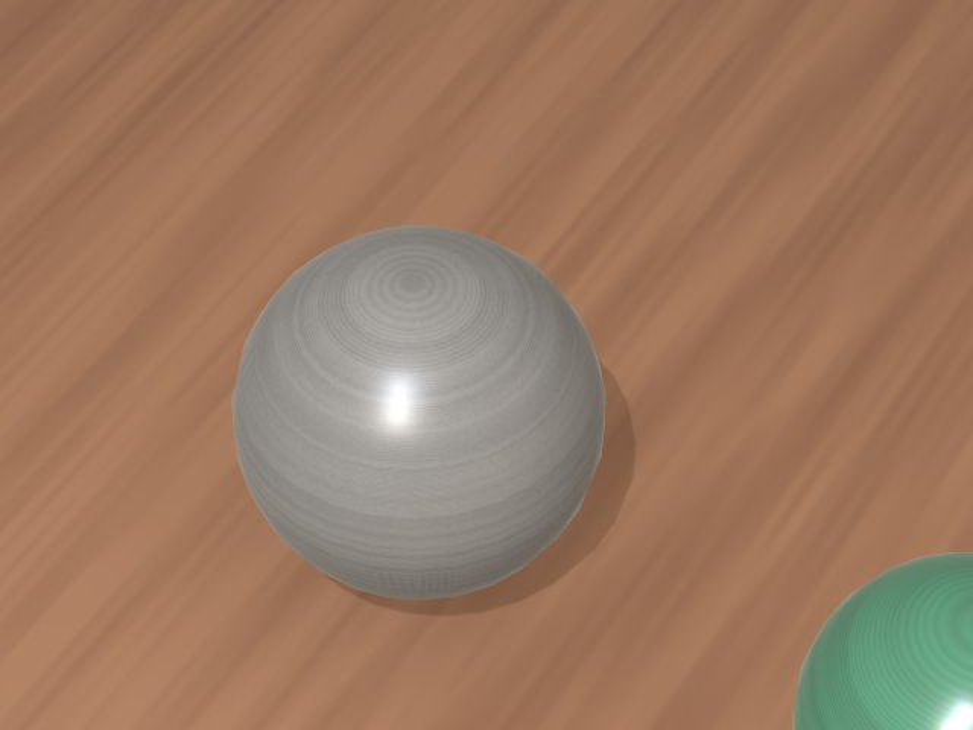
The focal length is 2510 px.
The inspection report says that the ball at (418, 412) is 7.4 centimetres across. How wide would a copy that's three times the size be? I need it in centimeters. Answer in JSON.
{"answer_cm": 22.2}
